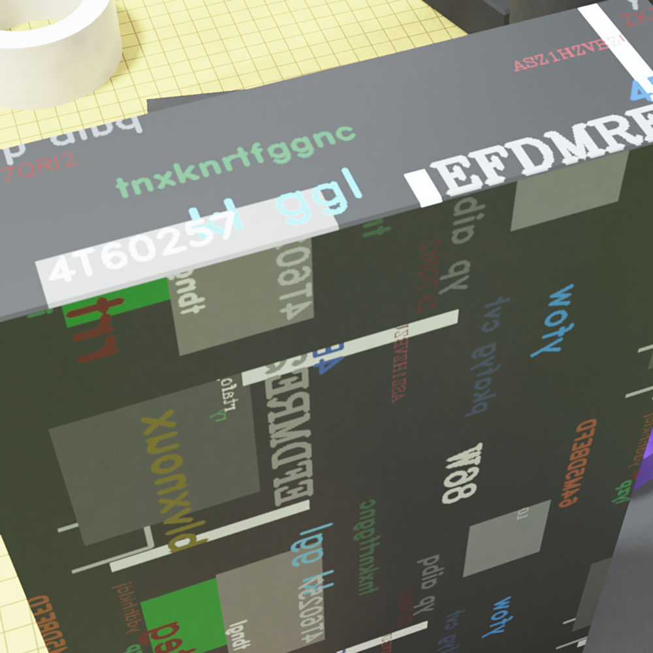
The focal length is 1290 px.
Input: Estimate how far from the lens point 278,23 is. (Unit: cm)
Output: 85.4cm.
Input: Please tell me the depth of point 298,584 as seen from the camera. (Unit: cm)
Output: 42.2cm.
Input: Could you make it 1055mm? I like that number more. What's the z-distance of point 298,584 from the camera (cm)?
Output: 42.2cm.
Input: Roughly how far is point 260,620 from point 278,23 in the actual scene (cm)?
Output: 51.8cm.
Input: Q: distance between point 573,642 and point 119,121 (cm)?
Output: 32.8cm.
